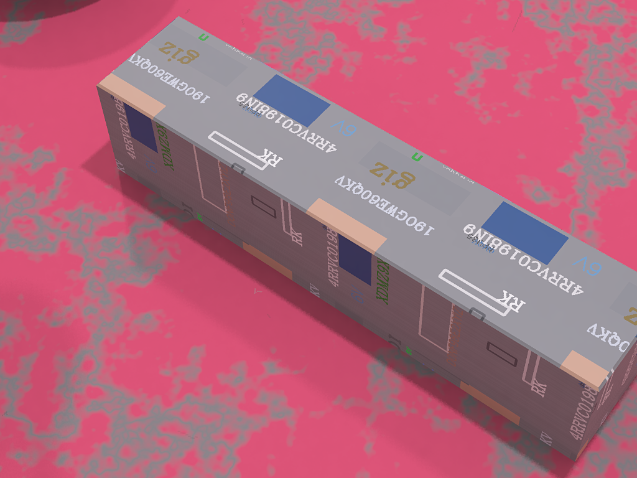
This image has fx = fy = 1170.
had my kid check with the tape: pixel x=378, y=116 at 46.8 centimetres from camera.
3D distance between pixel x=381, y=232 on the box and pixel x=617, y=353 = 8.2 centimetres.
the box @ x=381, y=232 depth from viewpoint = 37.5 centimetres.
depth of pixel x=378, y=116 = 46.8 centimetres.
